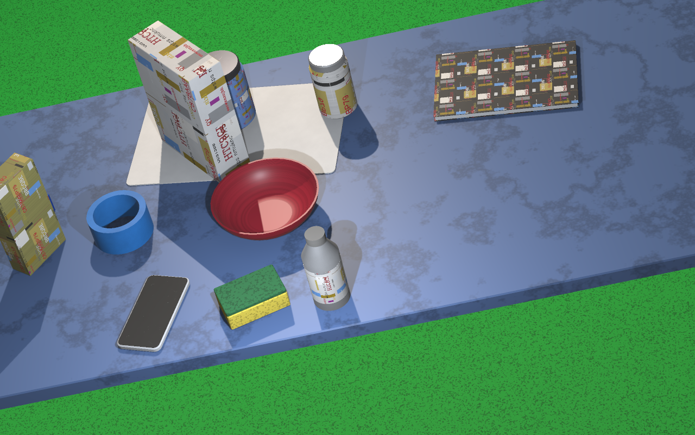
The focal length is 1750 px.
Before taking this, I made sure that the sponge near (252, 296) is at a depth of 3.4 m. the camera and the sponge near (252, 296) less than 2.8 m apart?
Nope.
